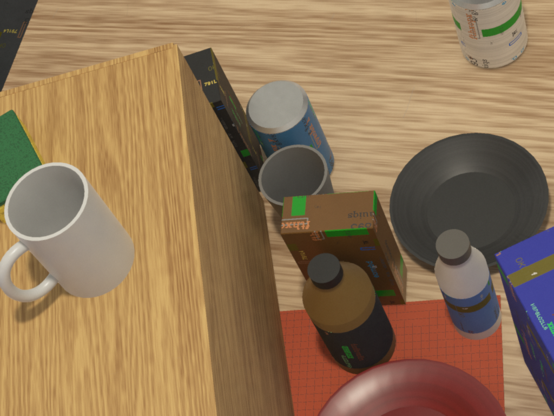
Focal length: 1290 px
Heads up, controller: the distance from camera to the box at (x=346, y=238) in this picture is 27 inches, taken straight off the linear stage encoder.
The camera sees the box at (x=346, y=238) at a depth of 27 inches.
